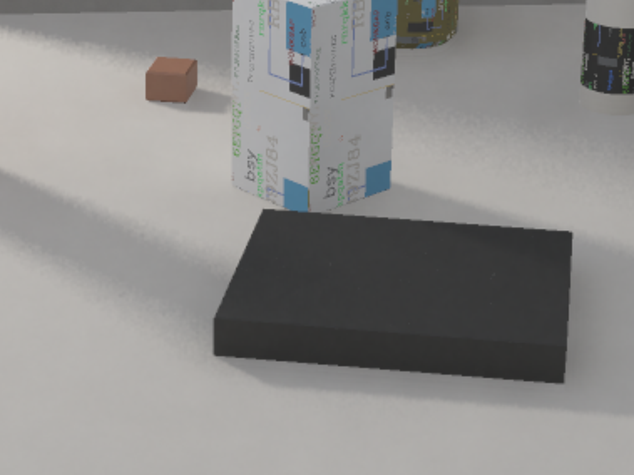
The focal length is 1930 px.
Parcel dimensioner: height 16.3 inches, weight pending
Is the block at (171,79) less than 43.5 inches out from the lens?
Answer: no
